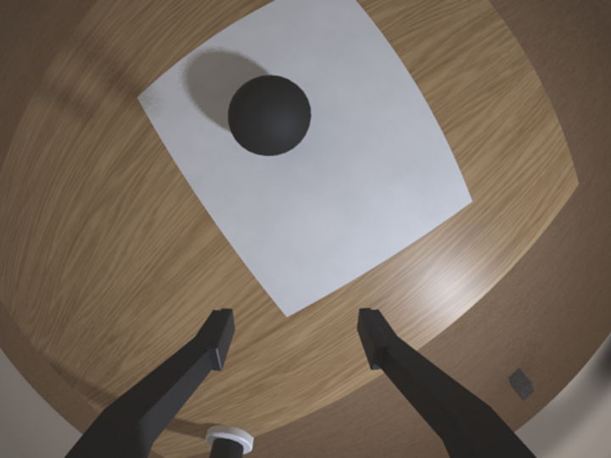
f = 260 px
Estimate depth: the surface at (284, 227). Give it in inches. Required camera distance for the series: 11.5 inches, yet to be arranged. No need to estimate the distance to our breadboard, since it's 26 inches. 11 inches
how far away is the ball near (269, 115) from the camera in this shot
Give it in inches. 7.2 inches
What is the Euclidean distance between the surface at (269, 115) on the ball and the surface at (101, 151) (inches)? 9.3 inches
